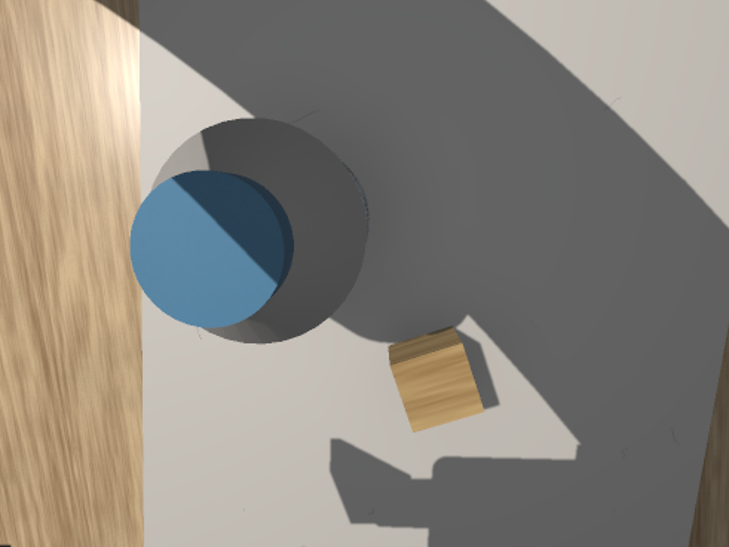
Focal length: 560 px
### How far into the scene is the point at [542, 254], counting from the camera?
244 mm

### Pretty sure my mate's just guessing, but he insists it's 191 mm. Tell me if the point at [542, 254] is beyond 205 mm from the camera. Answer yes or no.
yes

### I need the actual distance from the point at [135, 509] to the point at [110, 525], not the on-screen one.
17 mm

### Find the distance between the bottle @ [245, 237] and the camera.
104 mm

